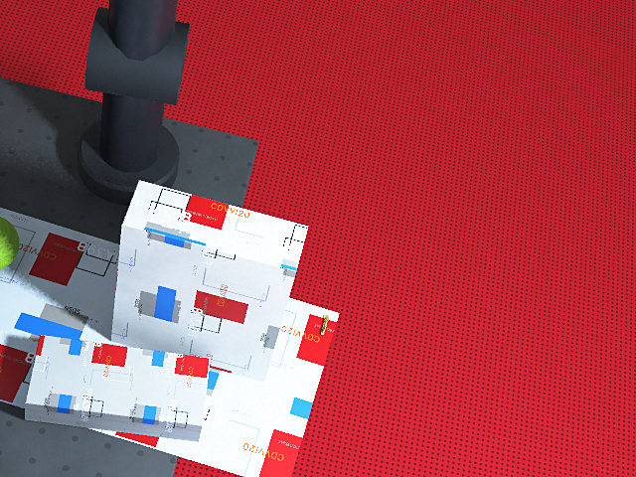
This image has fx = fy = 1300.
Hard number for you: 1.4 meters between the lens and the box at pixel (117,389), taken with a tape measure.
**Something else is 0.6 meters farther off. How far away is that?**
2 meters.

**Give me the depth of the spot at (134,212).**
1.31 meters.

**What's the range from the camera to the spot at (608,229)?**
2.53 meters.

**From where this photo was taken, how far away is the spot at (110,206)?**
1.59 meters.

